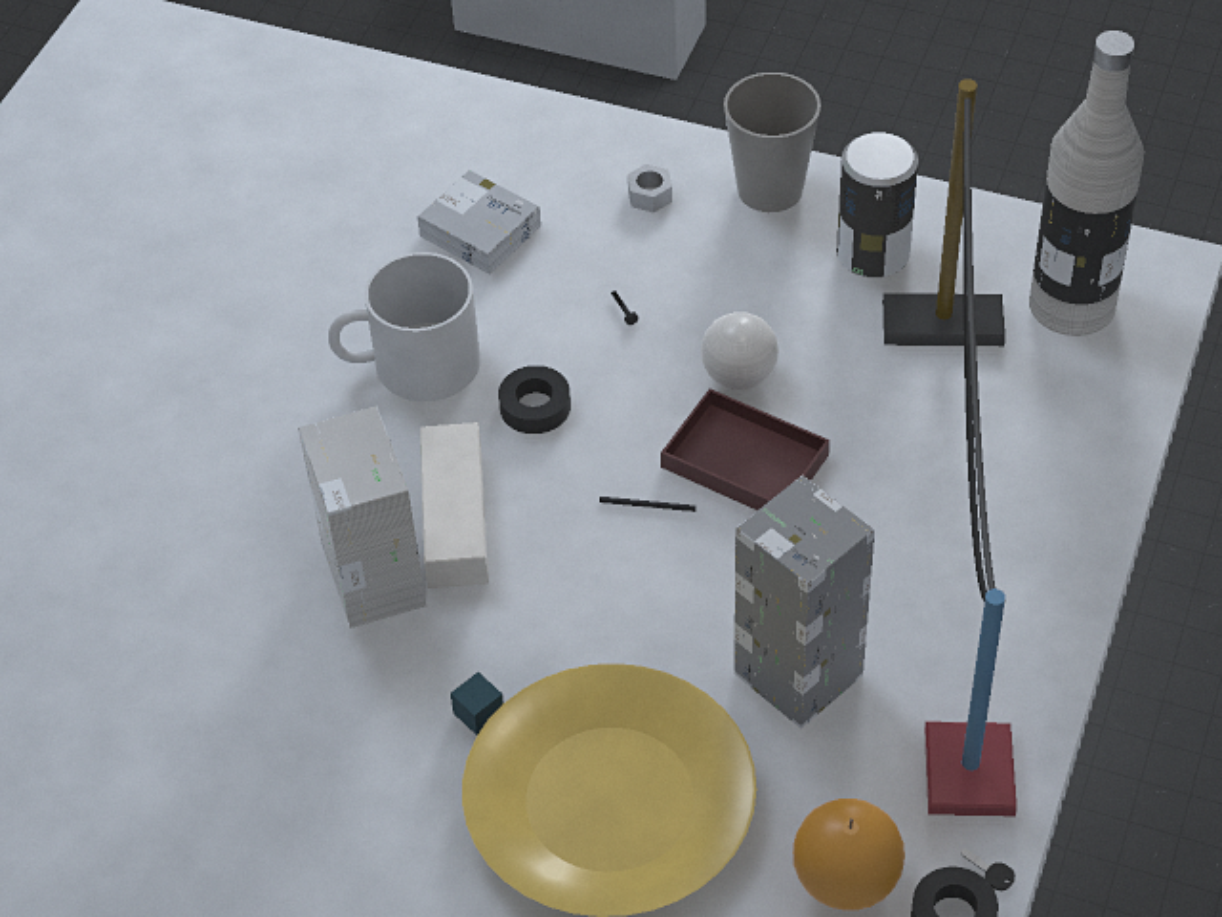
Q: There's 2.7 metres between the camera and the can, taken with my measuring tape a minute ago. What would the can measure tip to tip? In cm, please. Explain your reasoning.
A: Distance from the camera ≈ 270.0 cm (given)
Edges: (870, 275), (882, 134)
Span in the image = √((882 - 870)² + (275 - 134)²) = 142 px
Focal length ≈ 2450 px
Actual span = distance from the camera · span in the image / focal length = 270.0 · 142 / 2450 = 15.6 cm
